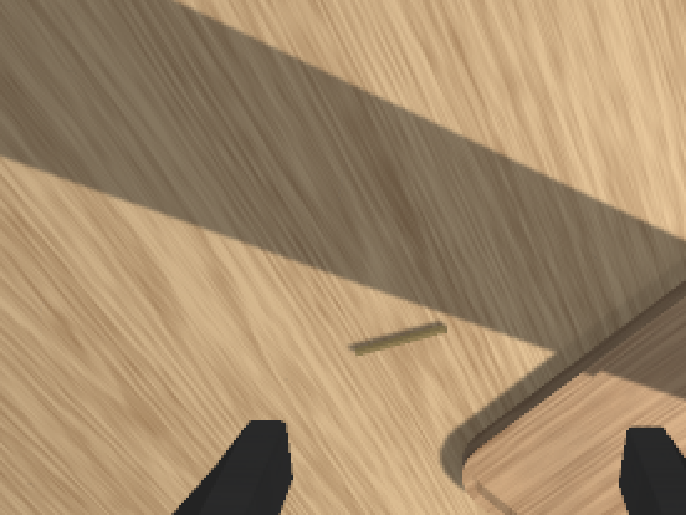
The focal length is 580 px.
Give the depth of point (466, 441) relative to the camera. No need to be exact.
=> That's 33cm.
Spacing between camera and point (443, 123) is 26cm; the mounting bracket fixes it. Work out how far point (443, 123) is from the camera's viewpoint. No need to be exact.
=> That's 26cm.
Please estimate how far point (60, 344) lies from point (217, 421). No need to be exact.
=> Straight line: 9cm.
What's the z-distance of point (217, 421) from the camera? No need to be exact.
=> That's 35cm.
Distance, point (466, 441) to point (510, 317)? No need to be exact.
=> 9cm
